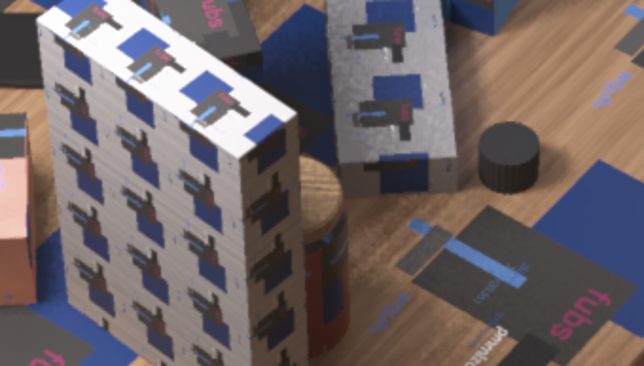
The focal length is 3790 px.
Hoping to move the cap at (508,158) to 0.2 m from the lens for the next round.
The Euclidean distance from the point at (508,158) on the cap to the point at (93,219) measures 0.3 m.
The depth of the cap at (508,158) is 2.7 m.
